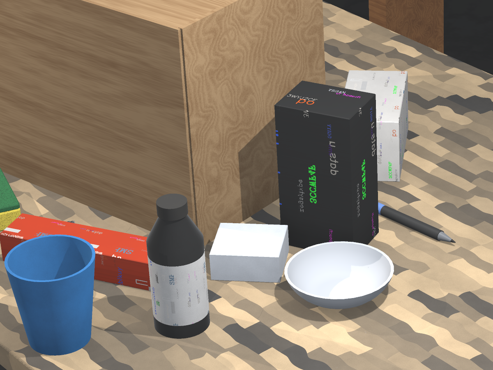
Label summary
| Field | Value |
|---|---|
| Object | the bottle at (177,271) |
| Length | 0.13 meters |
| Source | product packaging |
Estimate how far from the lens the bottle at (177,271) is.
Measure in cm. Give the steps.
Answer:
Real span = 13.0 cm, as given
Endpoints: (171, 193), (183, 338)
Apparent span = √((183 − 171)² + (338 − 193)²) = 145 px
Focal length ≈ 1780 px
Depth = focal length × real span ÷ apparent span = 1780 × 13.0 ÷ 145 = 159.6 cm
